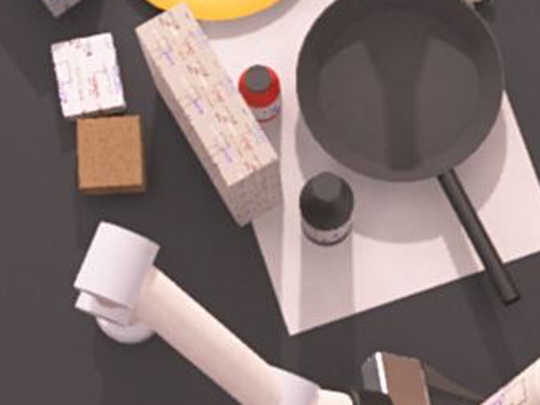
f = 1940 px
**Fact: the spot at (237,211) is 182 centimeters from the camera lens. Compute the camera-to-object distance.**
182 centimeters

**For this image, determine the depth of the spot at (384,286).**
190 centimeters

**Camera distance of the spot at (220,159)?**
169 centimeters

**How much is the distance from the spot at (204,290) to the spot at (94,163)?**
16 centimeters

